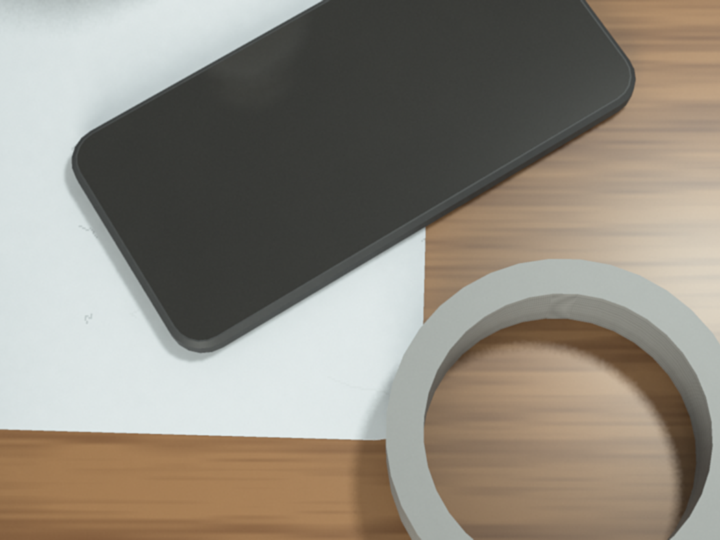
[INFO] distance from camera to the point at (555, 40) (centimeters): 47
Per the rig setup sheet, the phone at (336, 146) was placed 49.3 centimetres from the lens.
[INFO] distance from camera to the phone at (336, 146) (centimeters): 49.3
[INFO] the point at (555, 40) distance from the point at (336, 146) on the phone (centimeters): 7.8
